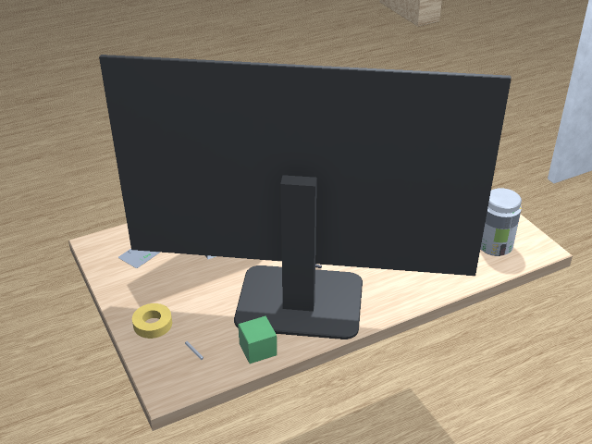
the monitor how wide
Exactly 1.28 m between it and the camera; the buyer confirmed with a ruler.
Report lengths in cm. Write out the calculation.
Distance from the camera = 128.0 cm (your figure)
Edge pixels: (122, 191), (487, 210)
Size in pixels = sqrt((487 - 122)^2 + (210 - 191)^2) = 365 px
Focal length: about 790 px
Actual size = distance from the camera * size in pixels / focal length = 128.0 * 365 / 790 = 59.1 cm
